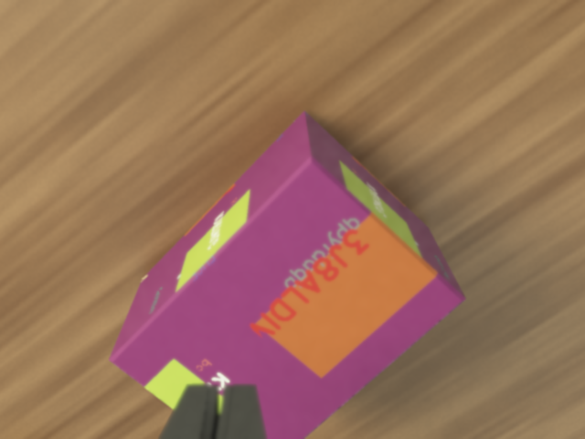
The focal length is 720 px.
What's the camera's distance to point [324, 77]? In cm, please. about 18.2 cm
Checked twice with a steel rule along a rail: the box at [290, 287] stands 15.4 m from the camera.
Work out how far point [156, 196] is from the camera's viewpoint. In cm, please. about 19.2 cm
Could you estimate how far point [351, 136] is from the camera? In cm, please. about 18.7 cm
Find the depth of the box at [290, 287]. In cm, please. About 15.4 cm, going by the photo. Is 15.4 m a typo?
